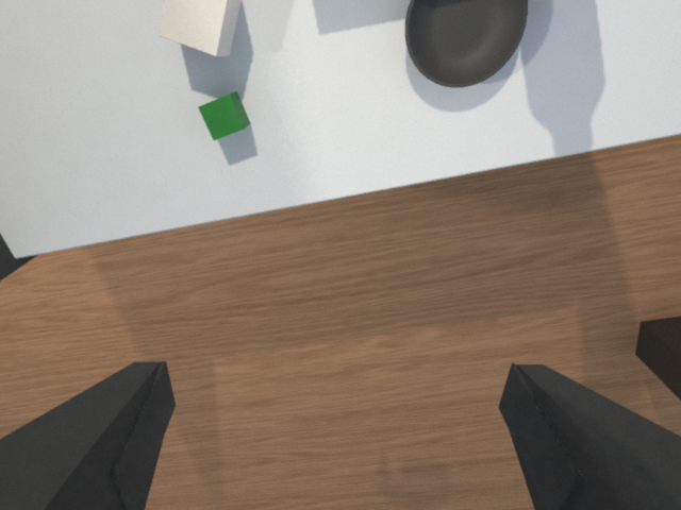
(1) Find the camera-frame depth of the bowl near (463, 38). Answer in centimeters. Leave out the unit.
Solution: 34.7
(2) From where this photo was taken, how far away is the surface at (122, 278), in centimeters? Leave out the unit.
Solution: 120.2
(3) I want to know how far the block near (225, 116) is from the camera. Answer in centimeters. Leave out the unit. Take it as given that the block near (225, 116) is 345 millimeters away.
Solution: 34.5
